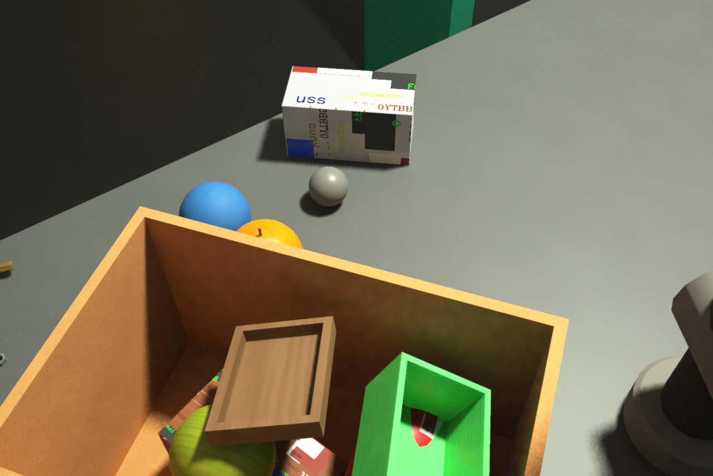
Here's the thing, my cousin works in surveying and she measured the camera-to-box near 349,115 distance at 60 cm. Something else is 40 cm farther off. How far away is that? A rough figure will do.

100 cm

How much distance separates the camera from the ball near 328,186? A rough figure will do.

58 cm

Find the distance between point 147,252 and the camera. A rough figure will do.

43 cm

